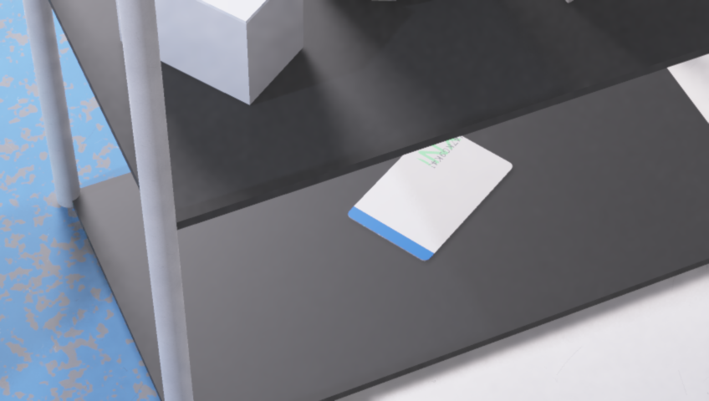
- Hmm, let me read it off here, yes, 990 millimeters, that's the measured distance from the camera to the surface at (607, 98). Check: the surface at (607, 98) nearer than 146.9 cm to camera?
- yes
